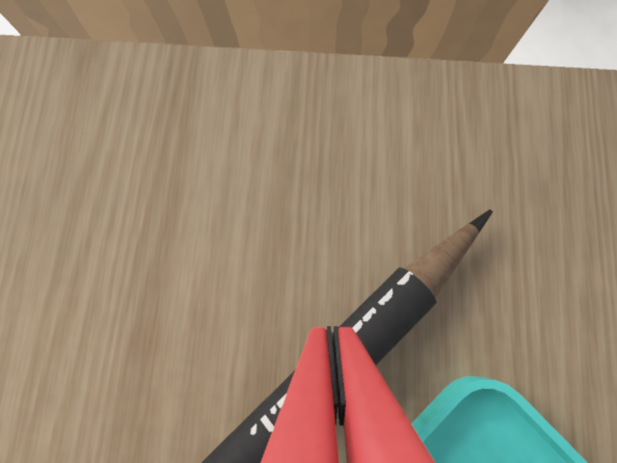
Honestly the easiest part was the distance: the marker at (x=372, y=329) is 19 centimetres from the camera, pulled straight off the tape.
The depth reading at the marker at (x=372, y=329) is 19 centimetres.
